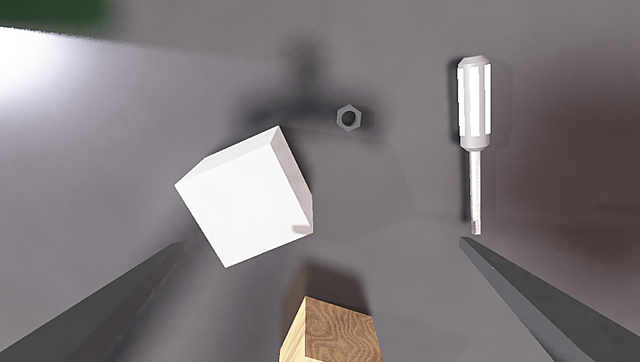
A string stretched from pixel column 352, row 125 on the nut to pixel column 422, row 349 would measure 182 mm.
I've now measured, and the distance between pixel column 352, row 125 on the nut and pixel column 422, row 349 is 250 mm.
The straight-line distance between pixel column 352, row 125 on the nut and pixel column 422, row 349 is 250 mm.
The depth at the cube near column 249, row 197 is 215 mm.
